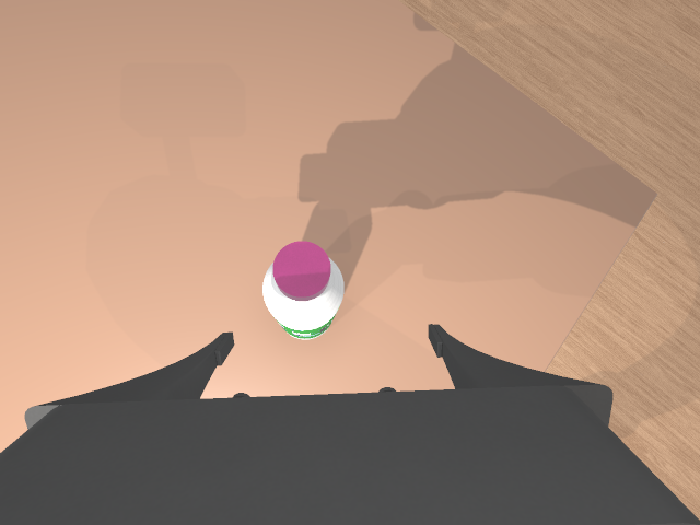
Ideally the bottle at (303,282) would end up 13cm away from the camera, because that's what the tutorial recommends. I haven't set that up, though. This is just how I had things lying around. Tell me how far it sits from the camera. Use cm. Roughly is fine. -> about 19cm
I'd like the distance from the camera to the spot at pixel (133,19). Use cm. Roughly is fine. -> about 41cm
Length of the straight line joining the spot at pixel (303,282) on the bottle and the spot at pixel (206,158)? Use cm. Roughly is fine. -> about 25cm
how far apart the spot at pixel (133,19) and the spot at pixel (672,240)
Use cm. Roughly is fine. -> about 167cm
